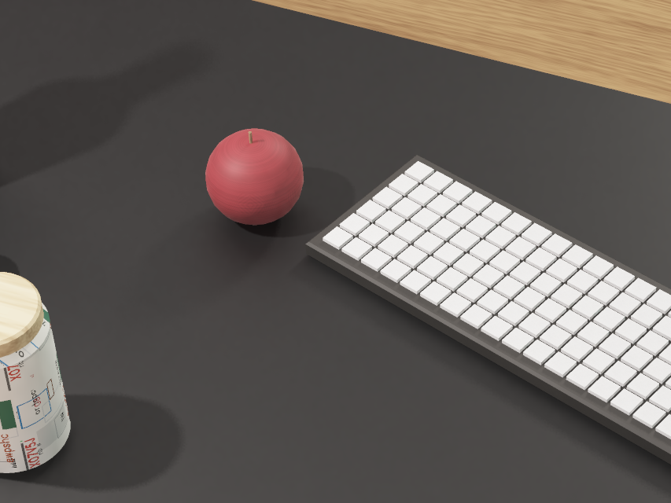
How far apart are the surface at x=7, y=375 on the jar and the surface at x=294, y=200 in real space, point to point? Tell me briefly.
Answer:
Close to 0.31 m.
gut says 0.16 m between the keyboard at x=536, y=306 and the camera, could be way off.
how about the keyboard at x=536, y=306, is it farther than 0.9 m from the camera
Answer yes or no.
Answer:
yes
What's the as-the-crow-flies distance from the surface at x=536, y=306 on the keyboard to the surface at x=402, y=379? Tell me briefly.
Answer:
0.11 m or so.
